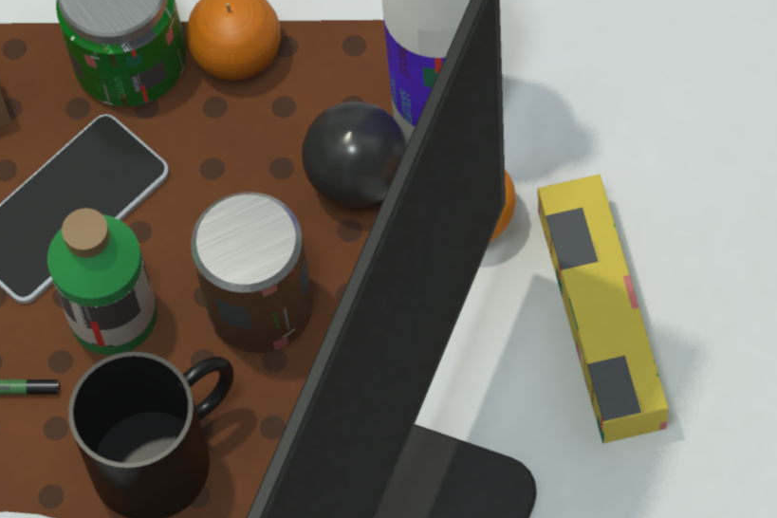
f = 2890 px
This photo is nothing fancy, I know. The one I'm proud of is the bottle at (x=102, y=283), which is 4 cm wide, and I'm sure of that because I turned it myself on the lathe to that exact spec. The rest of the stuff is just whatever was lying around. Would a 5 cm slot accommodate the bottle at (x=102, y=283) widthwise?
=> Yes
